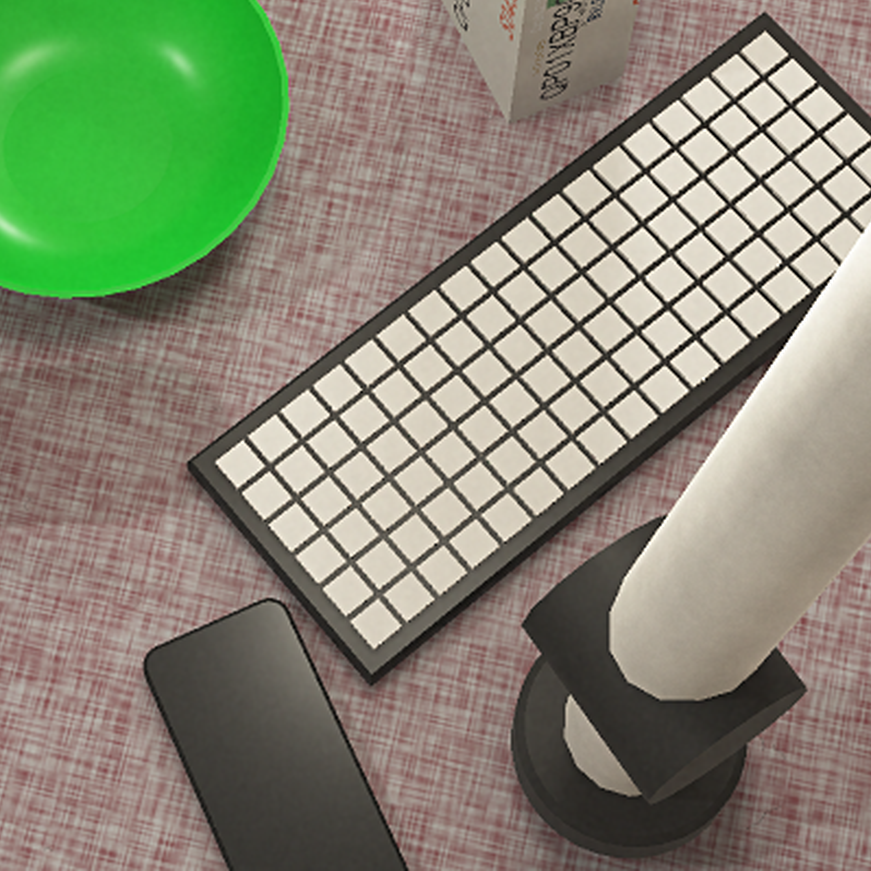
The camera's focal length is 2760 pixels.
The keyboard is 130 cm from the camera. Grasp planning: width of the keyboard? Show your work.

Distance ~ 130.0 cm (your figure)
Edges: (481, 231), (660, 449)
Apparent span = sqrt((660 - 481)**2 + (449 - 231)**2) = 282 px
Actual span = distance * apparent span / focal length = 130.0 * 282 / 2760 = 13.3 cm
